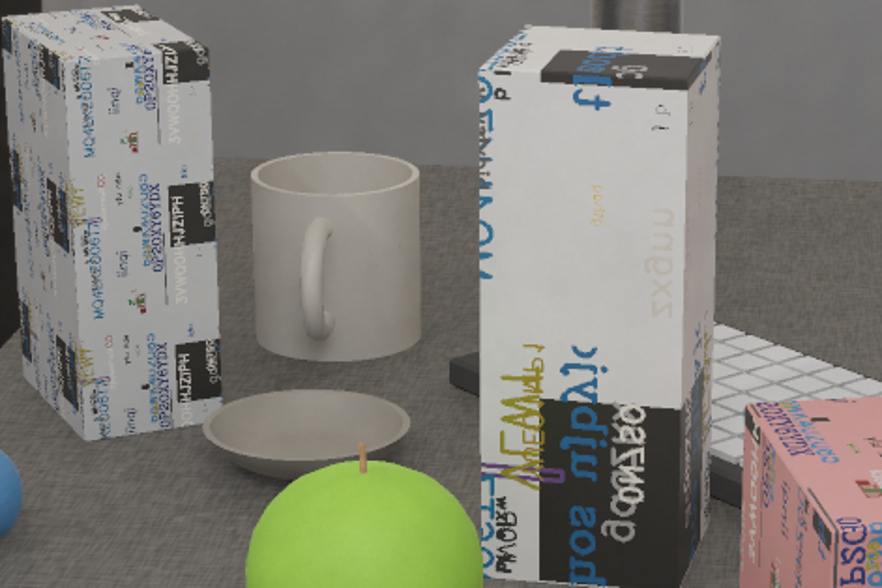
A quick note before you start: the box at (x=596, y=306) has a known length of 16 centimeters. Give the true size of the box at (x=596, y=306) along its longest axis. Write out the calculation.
Physical span = 16.0 cm (as stated)
There's nothing to calculate: the length is 16.0 cm.
